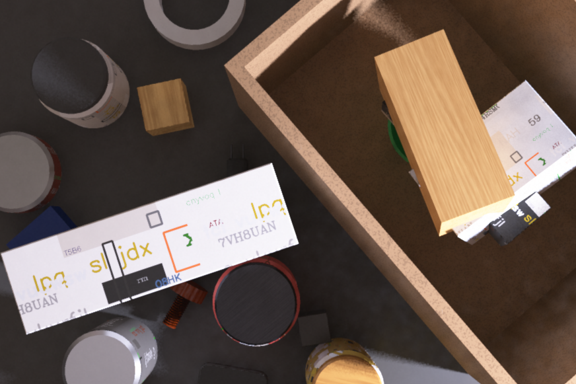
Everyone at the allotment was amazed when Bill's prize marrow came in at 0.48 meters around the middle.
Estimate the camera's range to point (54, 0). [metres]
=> 0.843 meters.
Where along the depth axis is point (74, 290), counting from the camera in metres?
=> 0.501 meters.
